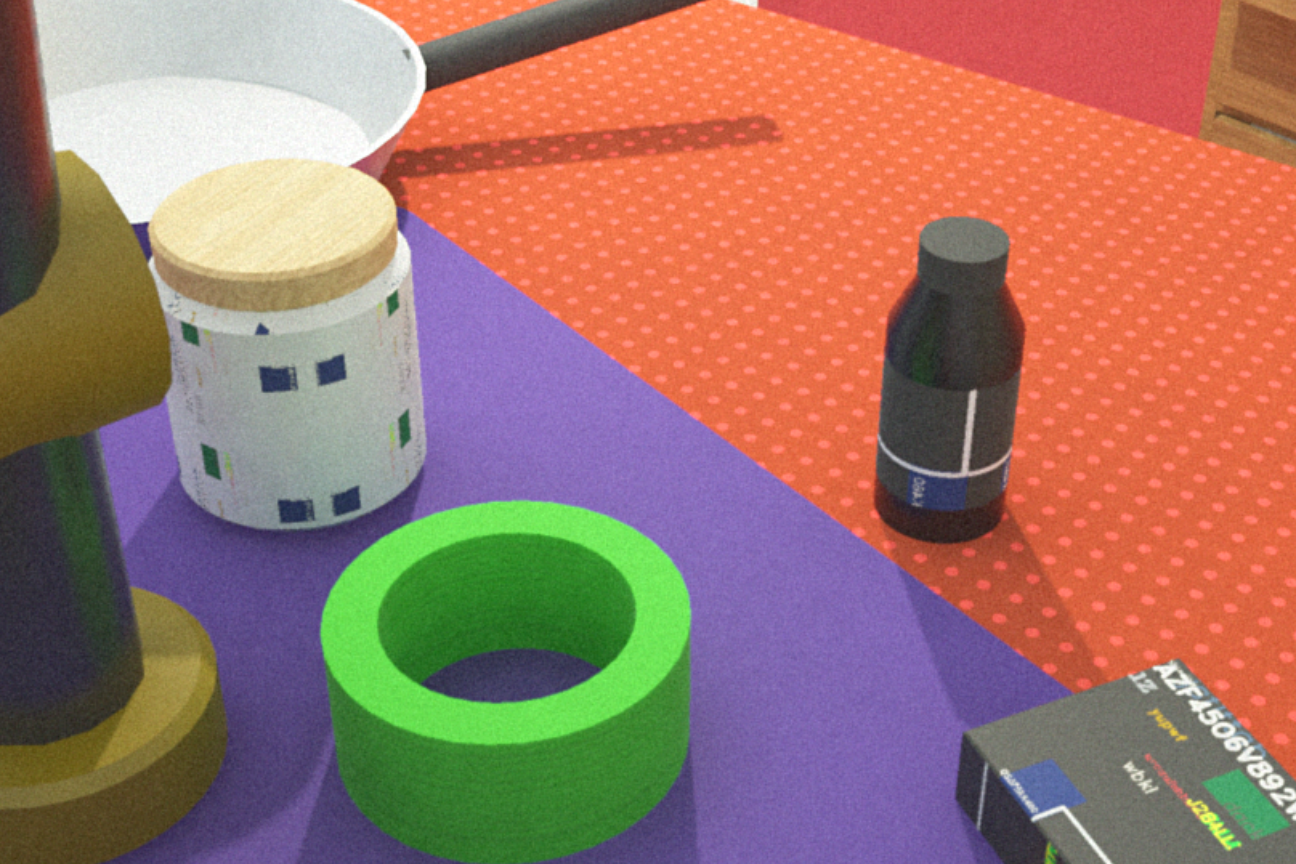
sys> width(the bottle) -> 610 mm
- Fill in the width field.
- It looks closer to 46 mm, so I'd double-check that 610 mm.
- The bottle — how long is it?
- about 116 mm
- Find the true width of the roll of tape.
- about 102 mm
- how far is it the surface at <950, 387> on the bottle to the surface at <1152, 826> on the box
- about 170 mm
